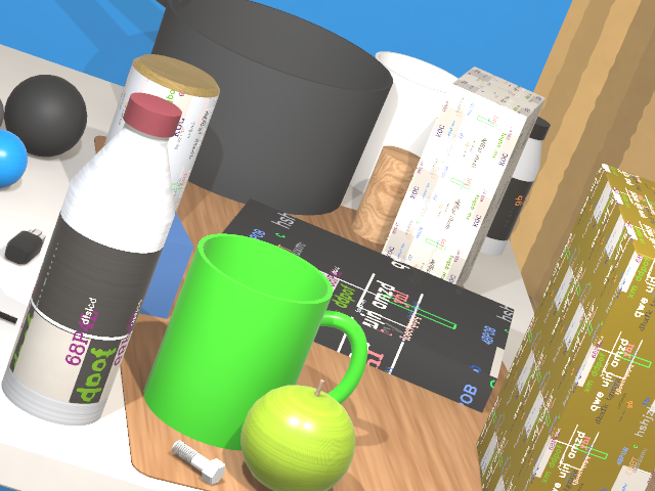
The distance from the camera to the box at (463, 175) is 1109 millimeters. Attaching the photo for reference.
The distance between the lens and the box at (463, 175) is 1109 millimeters.
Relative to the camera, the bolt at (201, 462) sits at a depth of 822 millimeters.
